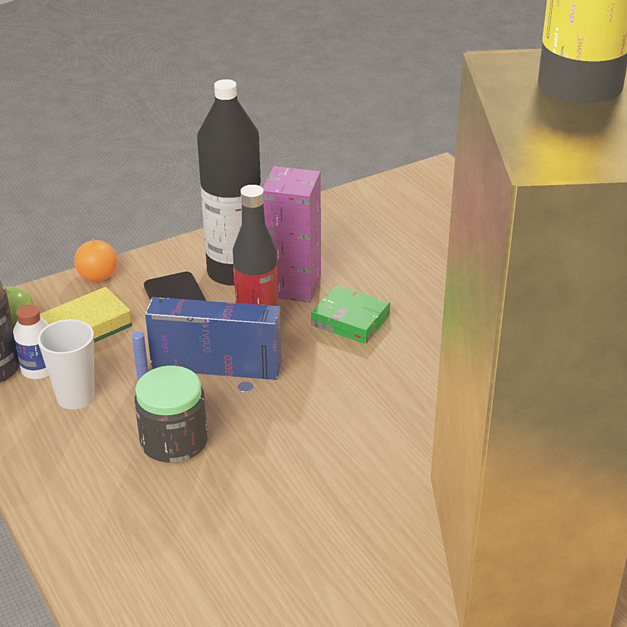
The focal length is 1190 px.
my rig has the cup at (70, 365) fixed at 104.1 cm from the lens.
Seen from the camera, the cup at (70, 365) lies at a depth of 104.1 cm.
